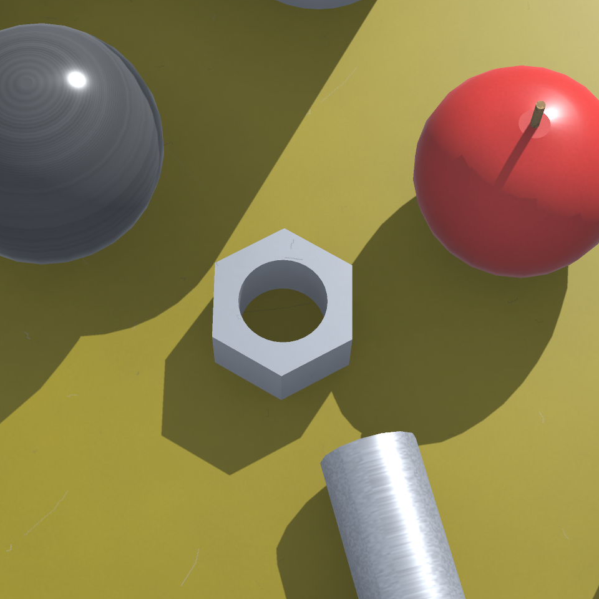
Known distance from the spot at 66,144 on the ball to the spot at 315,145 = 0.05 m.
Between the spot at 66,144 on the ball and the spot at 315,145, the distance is 0.05 m.
